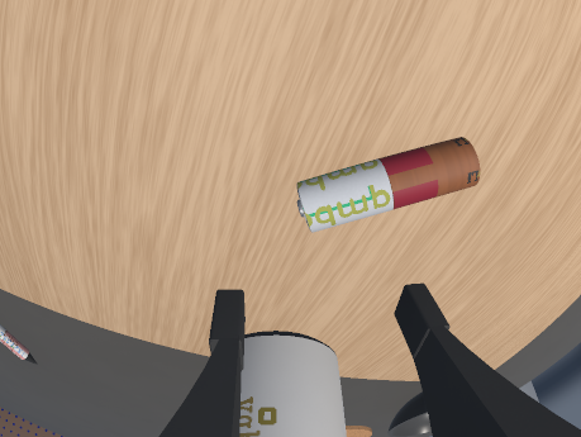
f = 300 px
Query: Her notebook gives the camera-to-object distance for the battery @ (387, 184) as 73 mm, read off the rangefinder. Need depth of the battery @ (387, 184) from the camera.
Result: 73 mm
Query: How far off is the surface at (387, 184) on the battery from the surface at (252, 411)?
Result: 91 mm
